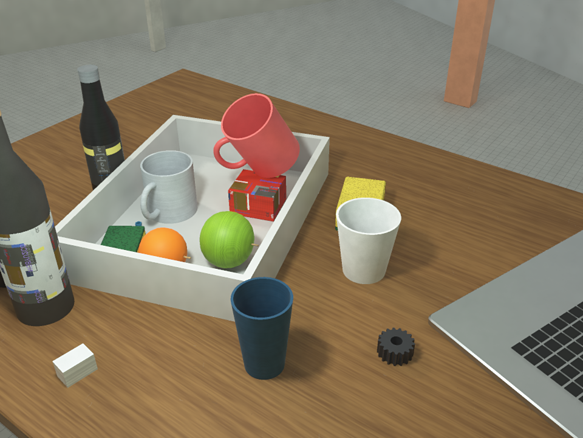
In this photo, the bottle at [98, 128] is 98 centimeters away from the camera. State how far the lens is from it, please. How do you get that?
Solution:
Distance from the camera ≈ 98.0 cm, as given
Answer: 98.0 cm
